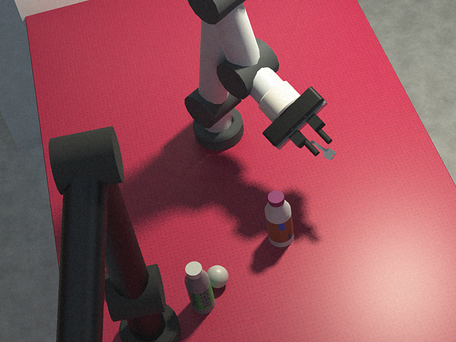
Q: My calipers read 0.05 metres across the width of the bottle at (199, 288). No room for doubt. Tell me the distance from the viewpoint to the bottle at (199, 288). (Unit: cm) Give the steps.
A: Physical size = 5.0 cm (your figure)
Opposite edges: (187, 291), (210, 284)
Size in the image = √((210 − 187)² + (291 − 284)²) = 24 px
Focal length ≈ 890 px
Distance from the camera = focal length × physical size / size in the image = 890 × 5.0 / 24 = 185.4 cm
